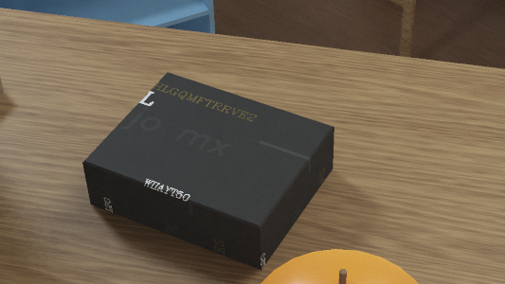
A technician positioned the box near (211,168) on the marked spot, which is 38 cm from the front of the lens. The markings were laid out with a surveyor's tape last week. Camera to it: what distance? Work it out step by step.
Distance = 38.0 cm (from the question)
There's nothing to calculate: the depth is 38.0 cm.
